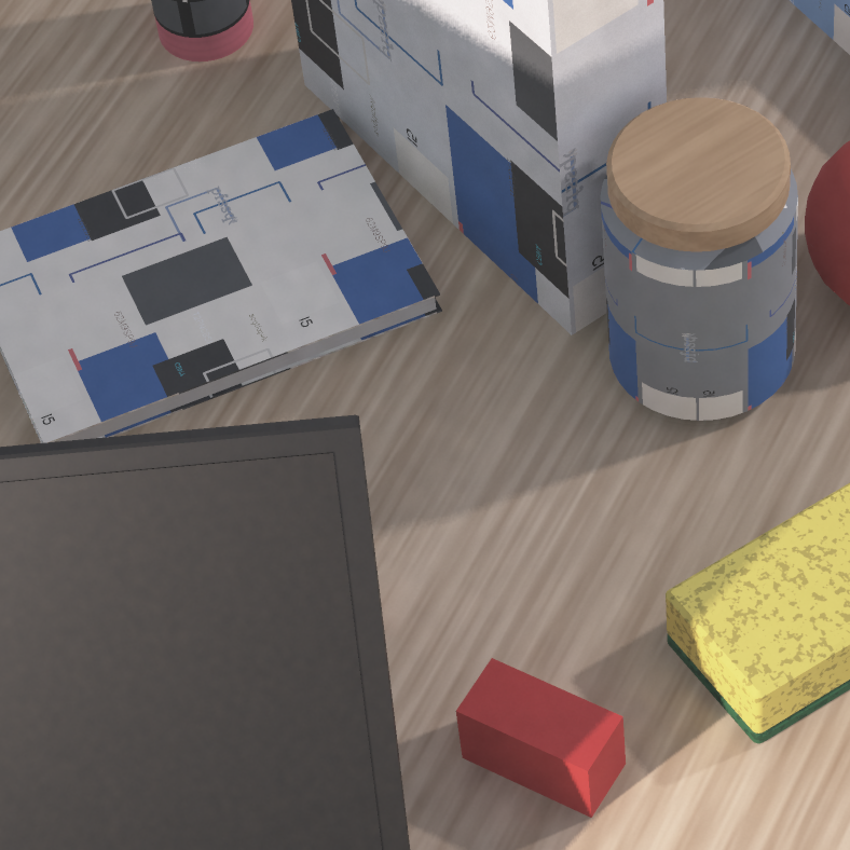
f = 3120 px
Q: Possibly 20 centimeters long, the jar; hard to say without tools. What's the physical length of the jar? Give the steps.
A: Distance from the camera ≈ 119.6 cm
Edges: (699, 97), (699, 420)
Span in pixels = 420 − 97 = 323 px
True span = distance from the camera × span in pixels / focal length = 119.6 × 323 / 3120 = 12.4 cm
